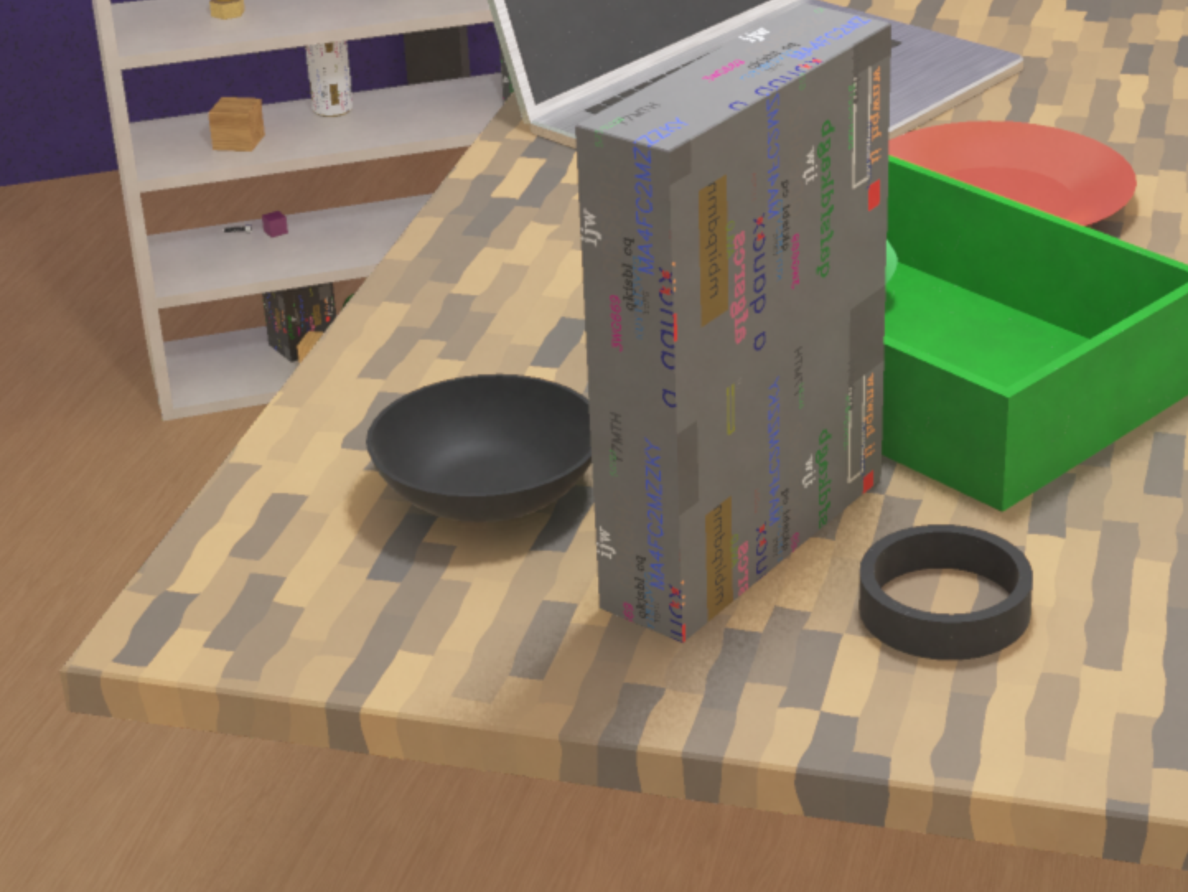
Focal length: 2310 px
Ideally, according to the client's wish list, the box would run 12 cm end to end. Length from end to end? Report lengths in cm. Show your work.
Distance from the camera ≈ 119.7 cm
Edges: (733, 40), (733, 599)
Apparent size = 599 - 40 = 559 px
Physical size = distance from the camera × apparent size / focal length = 119.7 × 559 / 2310 = 29.0 cm
